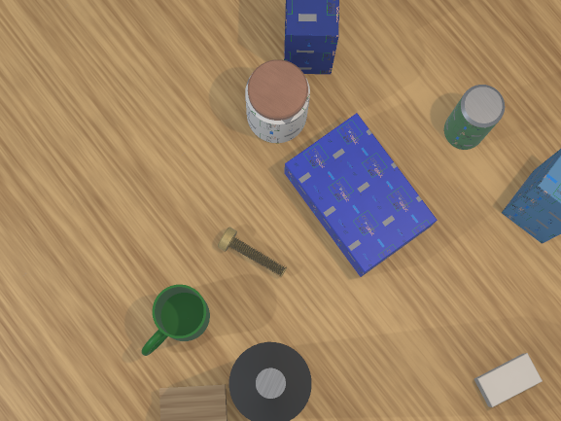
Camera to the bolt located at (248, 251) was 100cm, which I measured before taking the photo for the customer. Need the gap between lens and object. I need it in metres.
1 m

